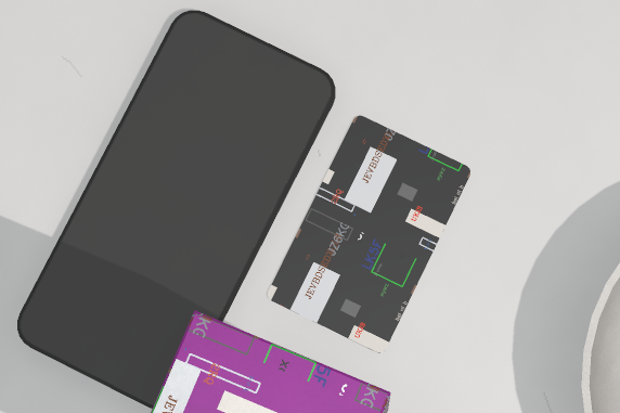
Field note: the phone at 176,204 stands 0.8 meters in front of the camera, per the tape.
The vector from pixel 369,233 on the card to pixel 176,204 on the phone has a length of 0.081 meters.
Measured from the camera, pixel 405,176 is 0.806 meters away.
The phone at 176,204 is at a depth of 0.8 meters.
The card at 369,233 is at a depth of 0.803 meters.
